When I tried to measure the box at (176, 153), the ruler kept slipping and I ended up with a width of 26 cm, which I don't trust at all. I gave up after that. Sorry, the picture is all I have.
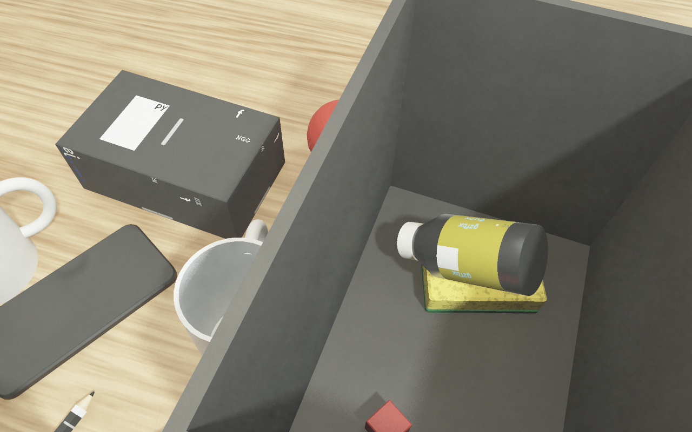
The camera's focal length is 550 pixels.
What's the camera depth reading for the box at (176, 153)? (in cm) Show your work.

True size ≈ 11.5 cm
Edges: (149, 211), (192, 90)
Apparent size = √((192 − 149)² + (211 − 90)²) = 128 px
Depth = focal length × true size ÷ apparent size = 550 × 11.5 ÷ 128 = 49.4 cm
